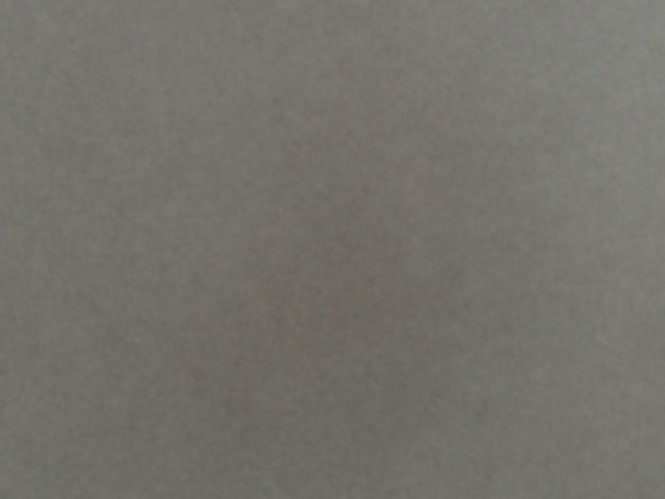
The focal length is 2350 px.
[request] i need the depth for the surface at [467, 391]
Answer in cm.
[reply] 36.3
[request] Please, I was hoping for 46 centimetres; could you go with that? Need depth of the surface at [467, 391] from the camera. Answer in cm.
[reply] 36.3
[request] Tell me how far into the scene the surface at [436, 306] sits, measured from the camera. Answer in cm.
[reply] 34.7
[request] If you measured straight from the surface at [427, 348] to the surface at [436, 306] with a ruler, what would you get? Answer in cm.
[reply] 0.7
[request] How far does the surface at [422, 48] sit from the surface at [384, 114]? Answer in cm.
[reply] 1.1
